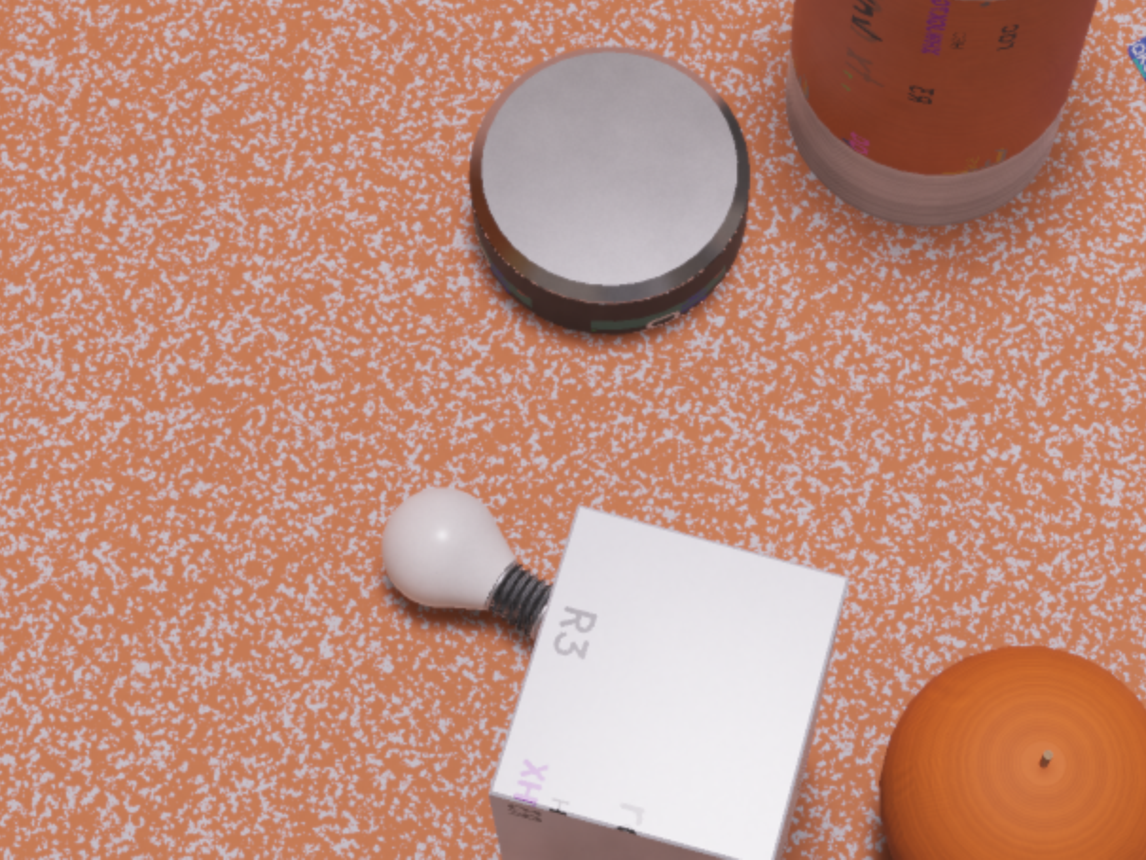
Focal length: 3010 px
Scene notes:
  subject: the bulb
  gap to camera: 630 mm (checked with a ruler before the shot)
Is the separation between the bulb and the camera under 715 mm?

yes

